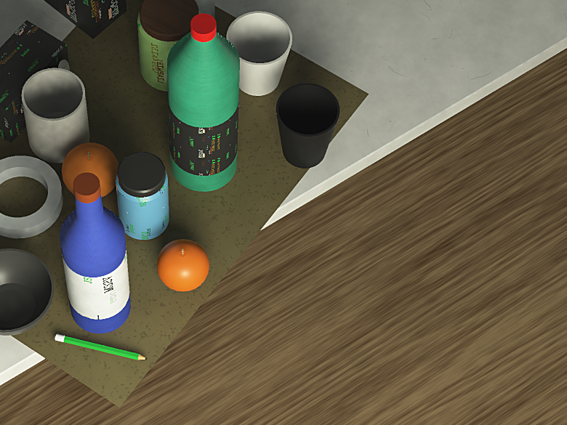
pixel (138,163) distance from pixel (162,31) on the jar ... 0.2 meters
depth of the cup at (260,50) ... 2.4 meters
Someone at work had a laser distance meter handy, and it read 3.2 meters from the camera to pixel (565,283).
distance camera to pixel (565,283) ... 3.2 meters
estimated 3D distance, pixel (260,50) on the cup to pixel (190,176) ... 0.2 meters
